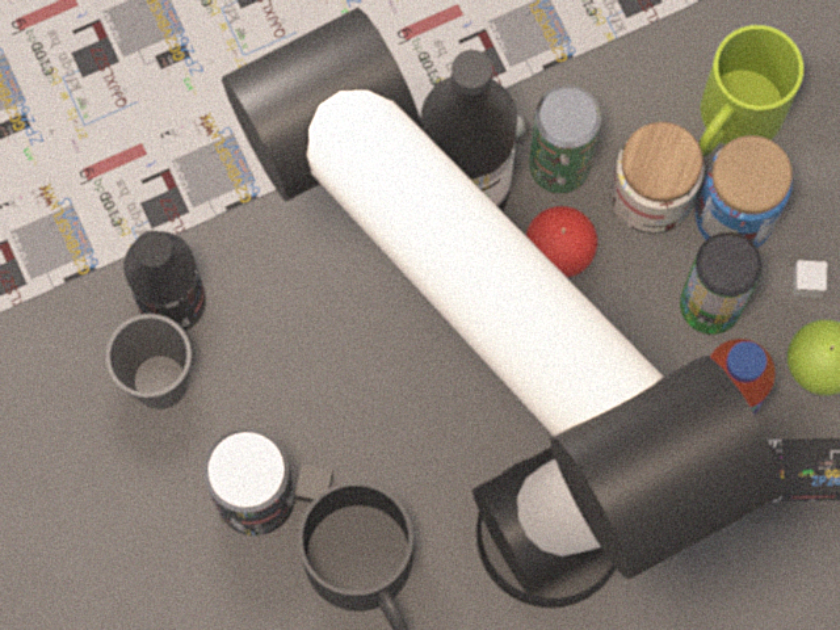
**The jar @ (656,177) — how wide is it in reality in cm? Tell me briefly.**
Just about 7 cm.

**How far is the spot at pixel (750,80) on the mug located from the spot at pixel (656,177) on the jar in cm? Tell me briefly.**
Approximately 18 cm.

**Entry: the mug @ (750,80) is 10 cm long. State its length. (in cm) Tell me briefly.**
10 cm.

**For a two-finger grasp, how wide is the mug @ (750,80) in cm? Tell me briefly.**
7 cm wide.

